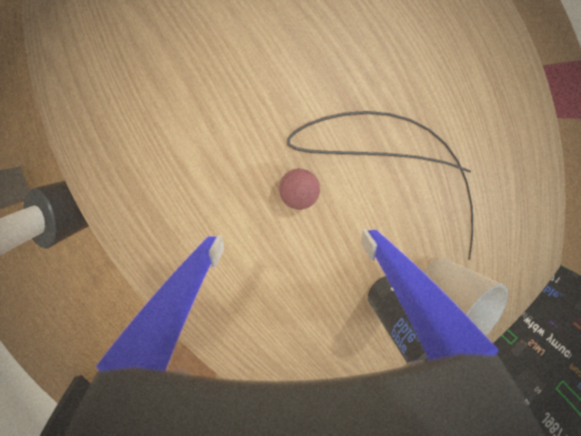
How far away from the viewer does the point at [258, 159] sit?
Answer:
approx. 23.6 cm
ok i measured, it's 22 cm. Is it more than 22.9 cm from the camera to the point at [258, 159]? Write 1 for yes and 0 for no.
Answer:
0
